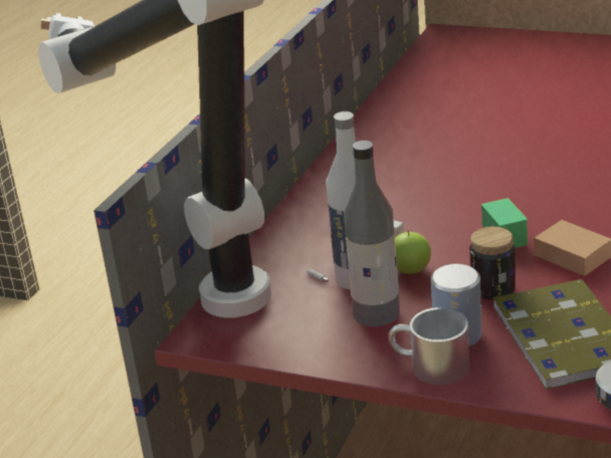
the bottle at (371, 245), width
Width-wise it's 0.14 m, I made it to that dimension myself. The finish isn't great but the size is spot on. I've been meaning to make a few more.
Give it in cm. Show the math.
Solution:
True size = 14.0 cm (from the question)
So the width is 14.0 cm.
